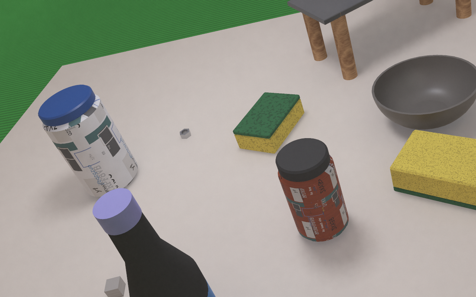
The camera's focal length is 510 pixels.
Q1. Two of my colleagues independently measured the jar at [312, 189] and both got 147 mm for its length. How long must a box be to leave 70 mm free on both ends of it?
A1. 287 mm.

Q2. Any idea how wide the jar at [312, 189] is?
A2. Around 73 mm.

